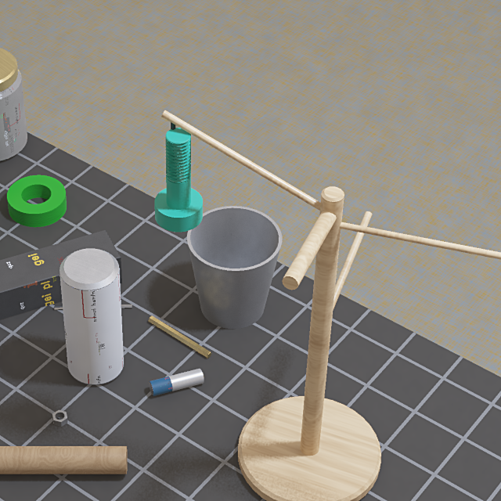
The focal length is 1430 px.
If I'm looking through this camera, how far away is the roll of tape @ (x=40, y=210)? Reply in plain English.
Close to 4.9 ft.

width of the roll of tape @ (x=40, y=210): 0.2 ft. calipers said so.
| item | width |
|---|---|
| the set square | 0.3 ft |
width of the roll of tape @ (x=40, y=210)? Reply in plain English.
0.2 ft wide.

